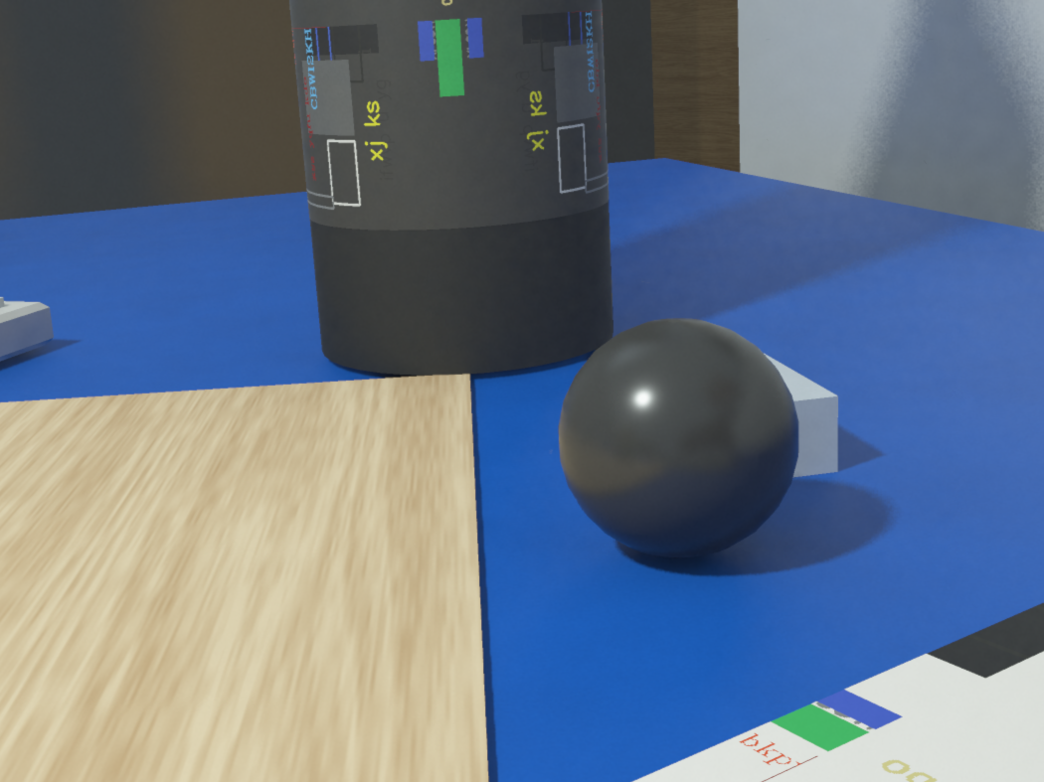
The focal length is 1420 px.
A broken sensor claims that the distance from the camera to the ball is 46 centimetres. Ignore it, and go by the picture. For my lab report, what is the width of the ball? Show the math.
Distance from the camera ≈ 24.4 cm
Edges: (559, 437), (798, 437)
Span in the image = 798 - 559 = 239 px
Physical span = distance from the camera × span in the image / focal length = 24.4 × 239 / 1420 = 4.1 cm
